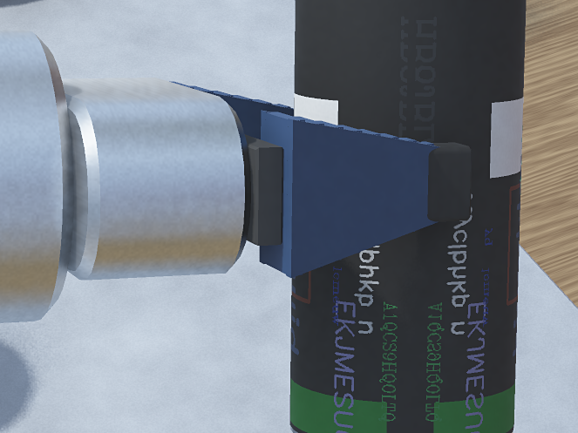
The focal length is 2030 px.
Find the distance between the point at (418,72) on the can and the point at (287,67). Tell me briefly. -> Straight line: 57.1 cm.
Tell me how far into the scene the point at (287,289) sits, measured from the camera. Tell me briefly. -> Roughly 88.9 cm from the viewpoint.
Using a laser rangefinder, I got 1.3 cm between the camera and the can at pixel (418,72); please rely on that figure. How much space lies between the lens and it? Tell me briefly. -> That 1.3 cm doesn't fit this picture. I'd estimate 44.3 cm.
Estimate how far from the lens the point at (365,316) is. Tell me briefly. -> It's 45.3 cm away.
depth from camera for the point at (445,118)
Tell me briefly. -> It's about 44.5 cm away.
